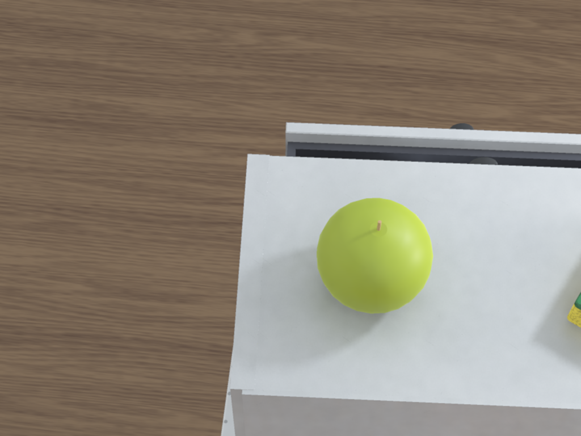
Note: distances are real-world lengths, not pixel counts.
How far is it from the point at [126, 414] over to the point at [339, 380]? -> I get 140.2 centimetres.
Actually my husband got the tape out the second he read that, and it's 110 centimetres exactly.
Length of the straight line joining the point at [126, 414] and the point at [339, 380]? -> 110 centimetres
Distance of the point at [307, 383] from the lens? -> The depth is 61.3 centimetres.
